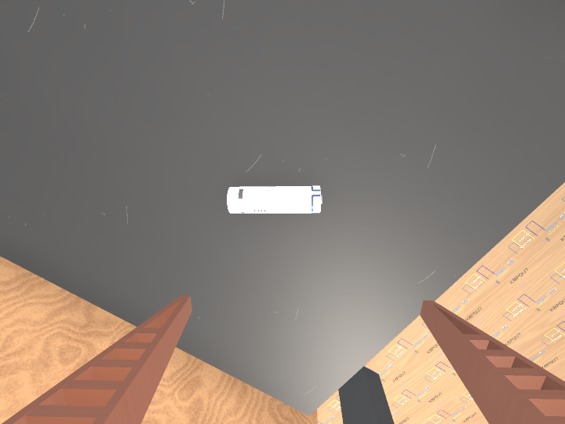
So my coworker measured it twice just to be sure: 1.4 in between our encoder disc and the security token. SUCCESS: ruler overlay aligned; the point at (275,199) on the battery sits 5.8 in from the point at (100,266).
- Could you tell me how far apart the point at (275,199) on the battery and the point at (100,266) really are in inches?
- In the real scene, the point at (275,199) on the battery and the point at (100,266) are separated by 5.8 in, point to point.
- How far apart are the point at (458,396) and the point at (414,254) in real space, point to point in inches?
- In the real scene, the point at (458,396) and the point at (414,254) are separated by 46.6 in, point to point.
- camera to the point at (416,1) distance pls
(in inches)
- The depth at the point at (416,1) is 5 in.
